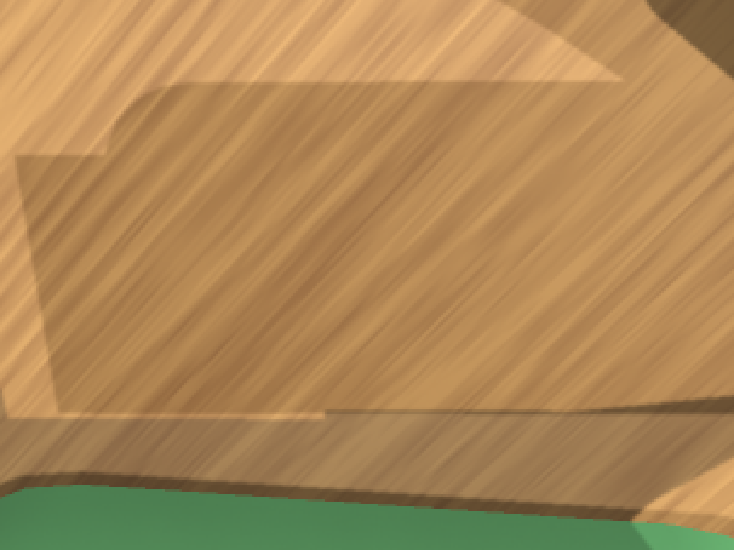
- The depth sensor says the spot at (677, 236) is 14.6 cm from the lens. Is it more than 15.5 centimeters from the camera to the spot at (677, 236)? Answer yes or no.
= no
